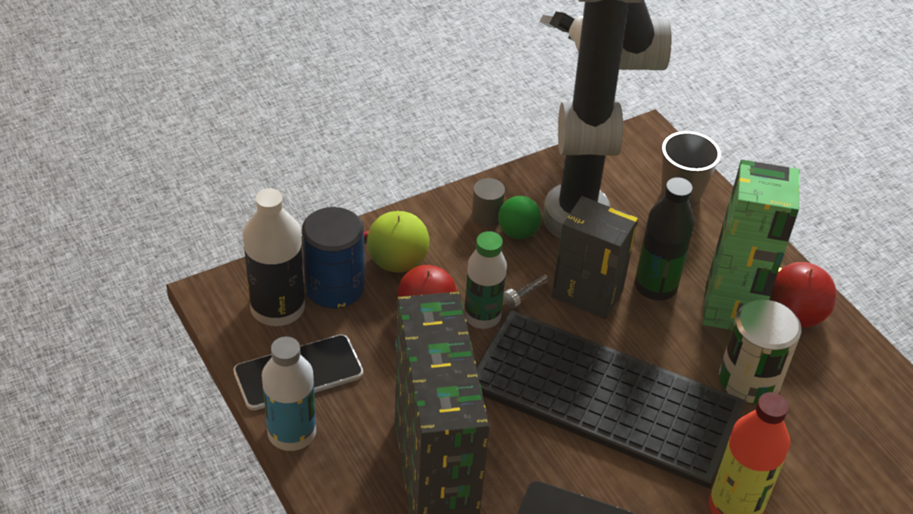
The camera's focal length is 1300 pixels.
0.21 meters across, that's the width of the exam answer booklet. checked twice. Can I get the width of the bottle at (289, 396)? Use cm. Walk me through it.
Distance from the camera ≈ 139.5 cm
Endpoints: (263, 395), (314, 392)
Apparent size = √((314 − 263)² + (395 − 392)²) = 51 px
True size = distance from the camera × apparent size / focal length = 139.5 × 51 / 1300 = 5.5 cm
